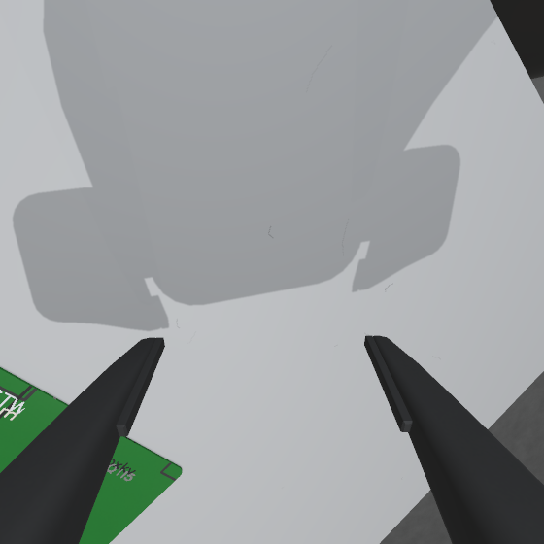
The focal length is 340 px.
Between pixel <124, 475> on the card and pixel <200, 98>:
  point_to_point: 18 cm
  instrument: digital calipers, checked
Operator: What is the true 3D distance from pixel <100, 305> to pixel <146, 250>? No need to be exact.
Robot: 3 cm
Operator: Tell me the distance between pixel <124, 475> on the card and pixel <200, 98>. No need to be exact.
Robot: 18 cm
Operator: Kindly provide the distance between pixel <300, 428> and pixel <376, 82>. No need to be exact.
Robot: 18 cm
